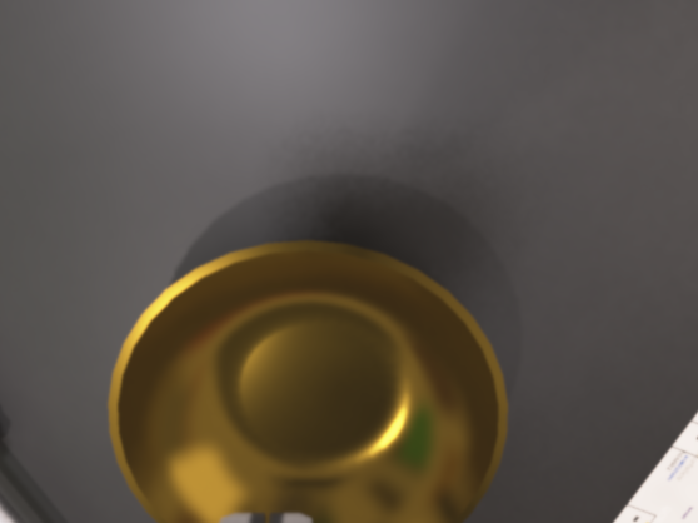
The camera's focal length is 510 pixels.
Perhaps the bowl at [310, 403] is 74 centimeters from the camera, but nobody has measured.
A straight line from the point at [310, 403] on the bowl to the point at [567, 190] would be 12.1 centimeters long.
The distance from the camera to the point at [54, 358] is 18.9 centimeters.
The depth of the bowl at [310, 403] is 19.4 centimeters.
